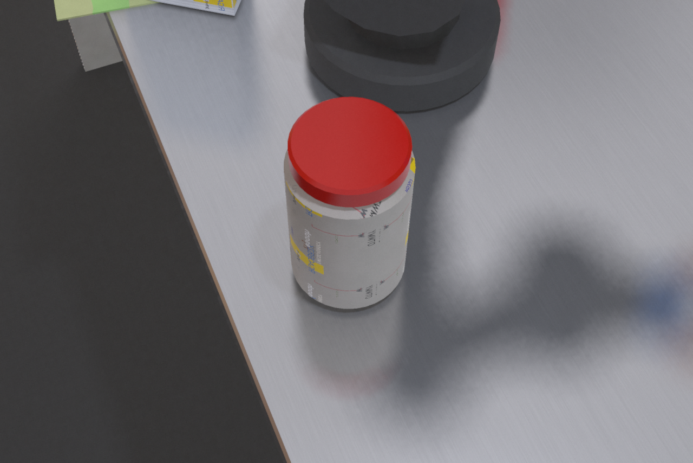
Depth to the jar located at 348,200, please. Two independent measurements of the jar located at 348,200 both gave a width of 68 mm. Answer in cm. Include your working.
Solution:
Physical size ≈ 6.8 cm (given)
Edges: (286, 203), (411, 203)
Apparent size = 411 − 286 = 125 px
Focal length ≈ 950 px
Distance = focal length × physical size ÷ apparent size = 950 × 6.8 ÷ 125 = 51.7 cm
